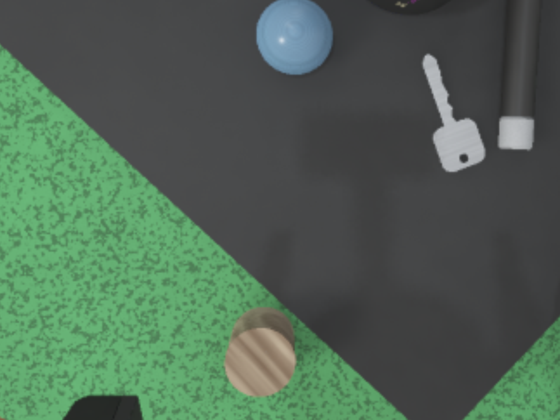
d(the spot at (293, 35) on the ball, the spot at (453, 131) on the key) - 0.078m.
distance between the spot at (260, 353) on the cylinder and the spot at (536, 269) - 0.122m.
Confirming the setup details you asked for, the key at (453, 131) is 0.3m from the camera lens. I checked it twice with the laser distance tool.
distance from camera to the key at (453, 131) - 0.3m.
